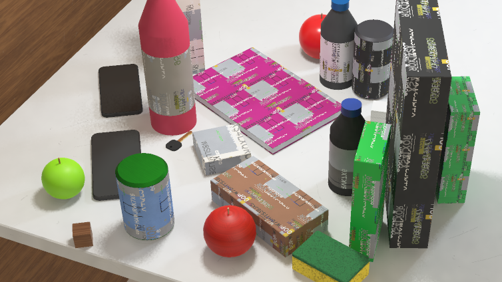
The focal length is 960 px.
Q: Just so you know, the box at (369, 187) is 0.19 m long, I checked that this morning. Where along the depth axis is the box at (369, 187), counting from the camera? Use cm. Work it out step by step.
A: Real size ≈ 19.0 cm (given)
Endpoints: (362, 253), (374, 121)
Size in pixels = √((374 - 362)² + (253 - 121)²) = 133 px
Depth = focal length × real size / size in pixels = 960 × 19.0 / 133 = 137.1 cm
